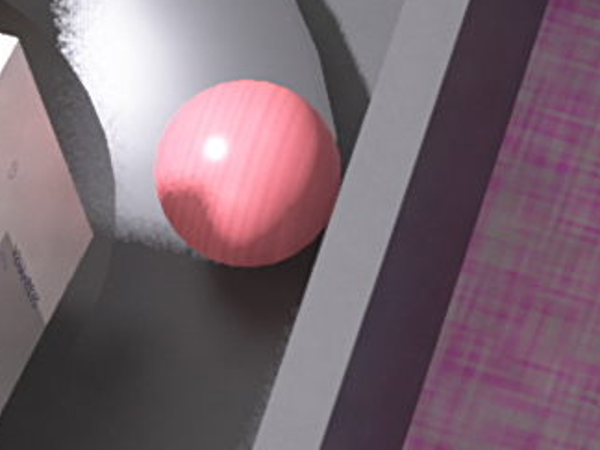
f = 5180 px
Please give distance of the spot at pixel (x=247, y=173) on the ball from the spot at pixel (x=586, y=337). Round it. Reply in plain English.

Between the spot at pixel (x=247, y=173) on the ball and the spot at pixel (x=586, y=337), the distance is 0.1 metres.

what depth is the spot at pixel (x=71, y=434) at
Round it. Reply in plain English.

The camera sees the spot at pixel (x=71, y=434) at a depth of 1.19 metres.

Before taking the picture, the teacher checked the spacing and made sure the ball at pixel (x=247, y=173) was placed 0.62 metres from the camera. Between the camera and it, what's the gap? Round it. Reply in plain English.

Seen from the camera, the ball at pixel (x=247, y=173) lies at a depth of 0.62 metres.

